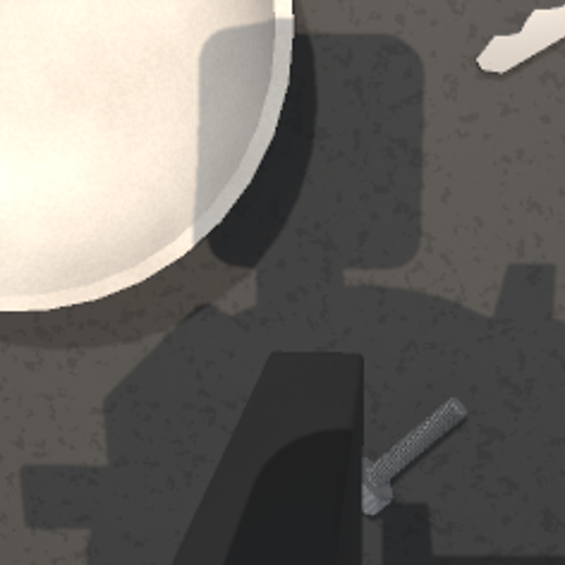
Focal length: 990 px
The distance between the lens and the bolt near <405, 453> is 21cm.
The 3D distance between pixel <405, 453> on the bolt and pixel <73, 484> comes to 8cm.
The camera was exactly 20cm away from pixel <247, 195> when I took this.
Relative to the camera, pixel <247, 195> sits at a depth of 20cm.
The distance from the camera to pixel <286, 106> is 19cm.
